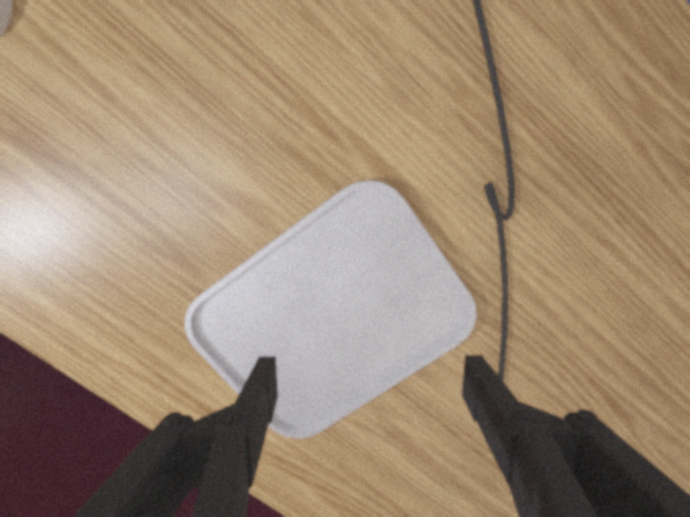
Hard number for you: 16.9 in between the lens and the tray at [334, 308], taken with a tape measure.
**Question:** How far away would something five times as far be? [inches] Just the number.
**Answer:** 84.5

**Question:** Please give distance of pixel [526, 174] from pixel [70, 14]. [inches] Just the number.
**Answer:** 16.9

